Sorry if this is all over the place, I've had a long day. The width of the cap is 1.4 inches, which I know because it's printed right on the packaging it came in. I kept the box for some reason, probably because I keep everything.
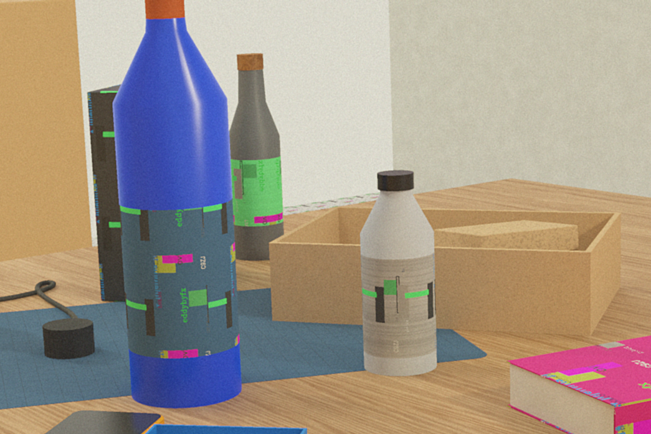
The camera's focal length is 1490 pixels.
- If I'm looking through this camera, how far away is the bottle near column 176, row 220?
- 36.2 inches
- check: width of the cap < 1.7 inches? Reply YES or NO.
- YES
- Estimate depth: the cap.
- 42.1 inches
